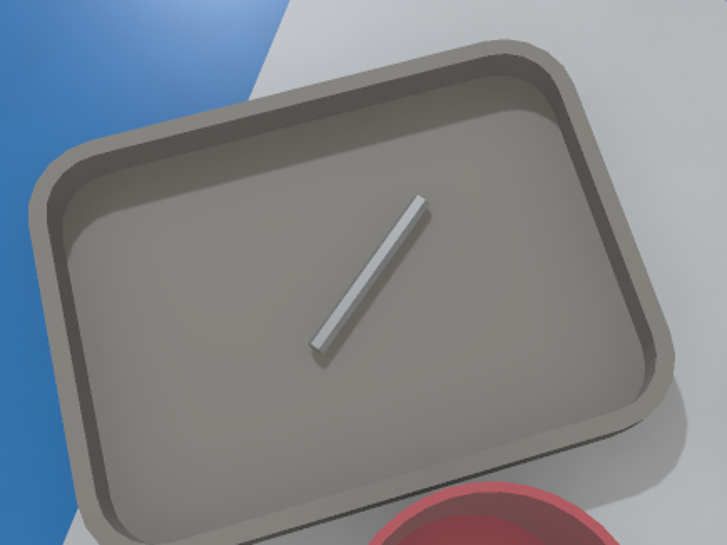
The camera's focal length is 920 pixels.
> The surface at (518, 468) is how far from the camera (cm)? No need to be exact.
37 cm
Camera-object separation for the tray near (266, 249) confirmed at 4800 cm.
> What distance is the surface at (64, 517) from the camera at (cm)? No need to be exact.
38 cm
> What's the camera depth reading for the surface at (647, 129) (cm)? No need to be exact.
42 cm
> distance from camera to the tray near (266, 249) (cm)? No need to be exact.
4800 cm can't be right. It looks like about 40 cm.
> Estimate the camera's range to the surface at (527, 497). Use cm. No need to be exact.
27 cm
